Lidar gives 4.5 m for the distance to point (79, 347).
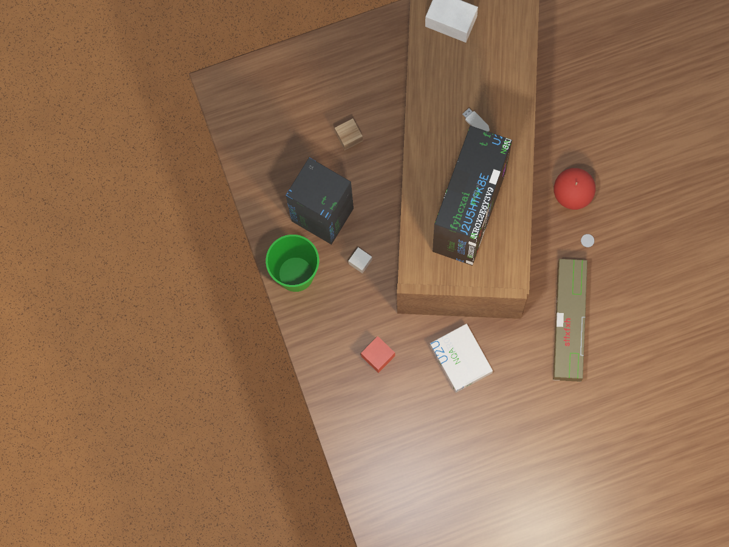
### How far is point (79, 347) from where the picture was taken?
4.5 m

